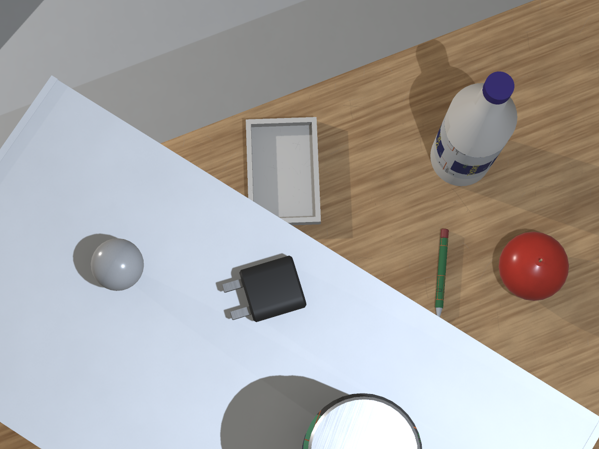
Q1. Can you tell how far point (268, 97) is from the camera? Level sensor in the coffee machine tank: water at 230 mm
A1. about 2530 mm

